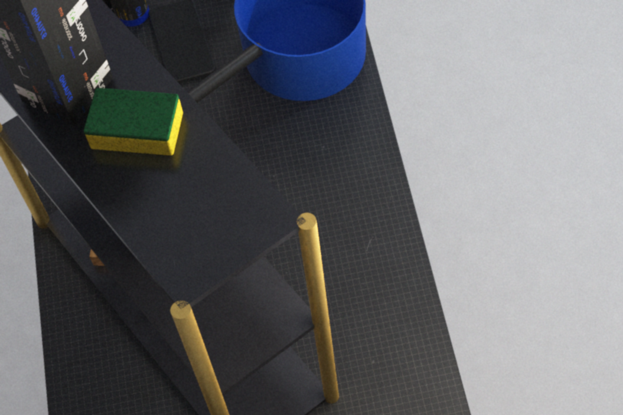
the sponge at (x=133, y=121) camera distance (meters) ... 1.22
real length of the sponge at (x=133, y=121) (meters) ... 0.09
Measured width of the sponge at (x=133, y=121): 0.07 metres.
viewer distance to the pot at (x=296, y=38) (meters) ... 2.07
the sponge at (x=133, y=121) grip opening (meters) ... 0.07
